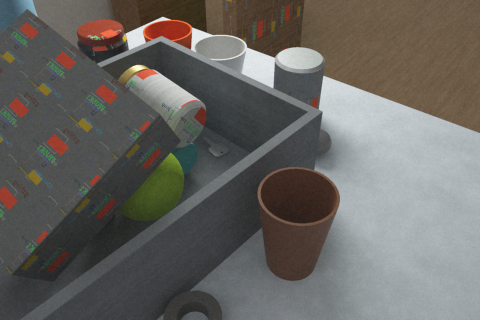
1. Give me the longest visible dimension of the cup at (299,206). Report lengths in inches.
4.8
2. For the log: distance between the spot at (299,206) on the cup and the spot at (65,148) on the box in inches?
10
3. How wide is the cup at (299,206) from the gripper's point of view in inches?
2.9
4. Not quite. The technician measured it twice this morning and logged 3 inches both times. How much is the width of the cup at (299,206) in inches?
3
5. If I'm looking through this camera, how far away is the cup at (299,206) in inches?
20.4
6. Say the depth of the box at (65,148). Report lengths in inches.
16.2
